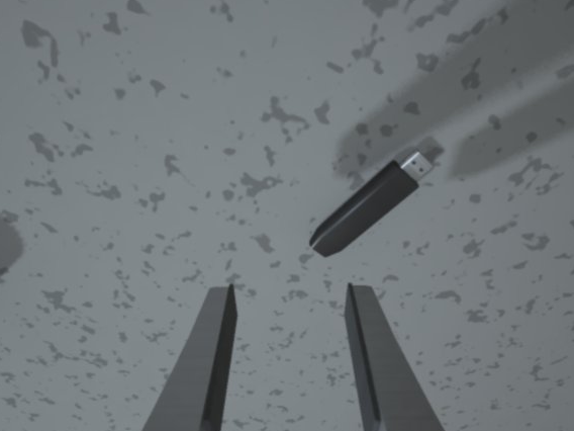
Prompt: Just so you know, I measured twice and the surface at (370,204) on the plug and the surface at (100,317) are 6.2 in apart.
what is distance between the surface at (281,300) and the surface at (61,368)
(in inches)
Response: 6

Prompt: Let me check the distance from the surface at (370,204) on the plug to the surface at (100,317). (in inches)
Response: 6.2

